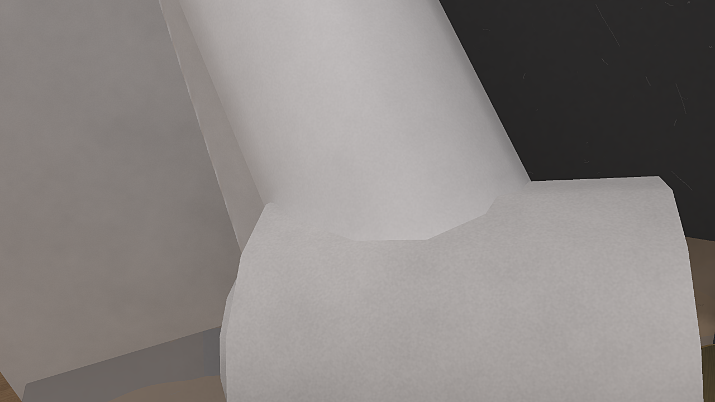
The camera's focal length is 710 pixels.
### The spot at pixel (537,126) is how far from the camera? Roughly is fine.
The depth of the spot at pixel (537,126) is 45 centimeters.

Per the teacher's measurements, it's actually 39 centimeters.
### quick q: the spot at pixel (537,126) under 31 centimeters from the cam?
No.

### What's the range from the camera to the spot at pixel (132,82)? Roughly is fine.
Seen from the camera, the spot at pixel (132,82) lies at a depth of 40 centimeters.

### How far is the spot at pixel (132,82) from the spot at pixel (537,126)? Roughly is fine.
In the real scene, the spot at pixel (132,82) and the spot at pixel (537,126) are separated by 23 centimeters, point to point.

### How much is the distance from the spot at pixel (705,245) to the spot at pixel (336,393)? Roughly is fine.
Measured in 3D, the distance from the spot at pixel (705,245) to the spot at pixel (336,393) is 42 centimeters.

